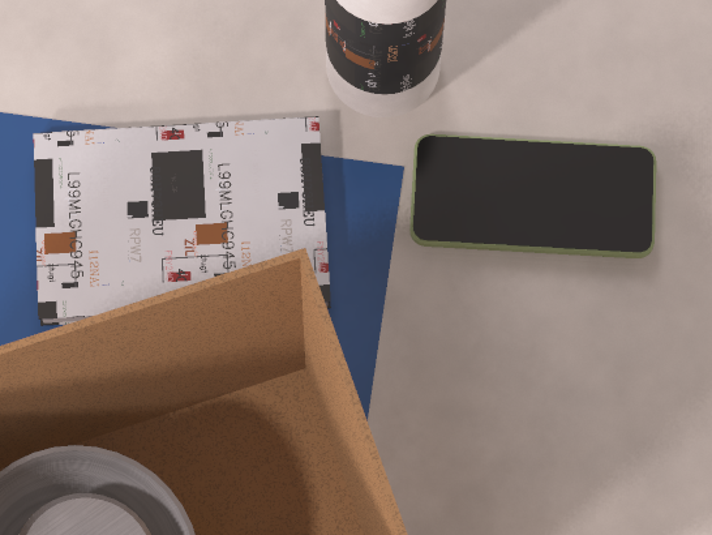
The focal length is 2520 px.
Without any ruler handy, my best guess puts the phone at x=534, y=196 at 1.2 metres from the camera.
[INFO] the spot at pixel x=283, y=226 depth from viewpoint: 1.6 metres.
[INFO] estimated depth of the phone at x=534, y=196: 1.6 metres.
